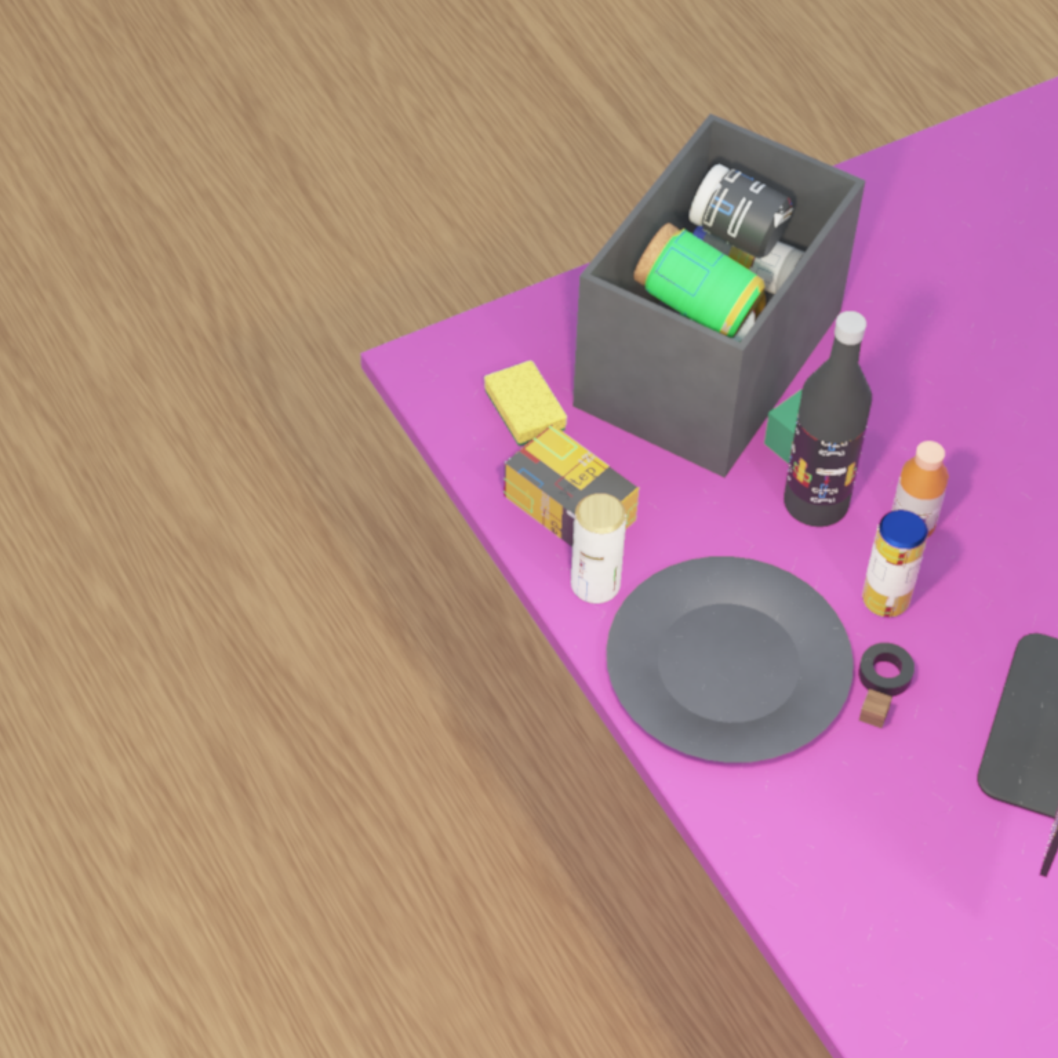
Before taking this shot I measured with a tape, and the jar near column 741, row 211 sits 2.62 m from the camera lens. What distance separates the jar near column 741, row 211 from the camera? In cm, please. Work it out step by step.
Distance from the camera ≈ 262.0 cm (given)
There's nothing to calculate: the depth is 262.0 cm.
